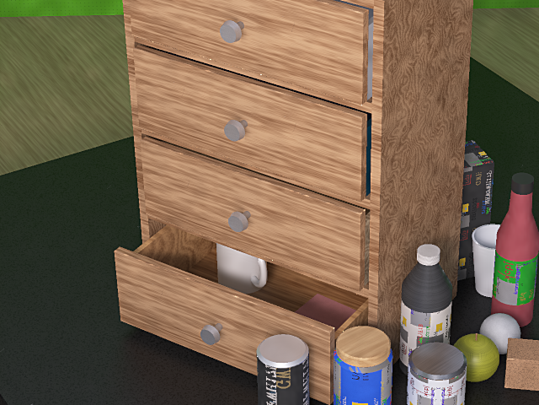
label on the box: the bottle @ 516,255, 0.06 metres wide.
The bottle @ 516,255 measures 0.06 metres across.
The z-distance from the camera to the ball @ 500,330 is 2.09 metres.
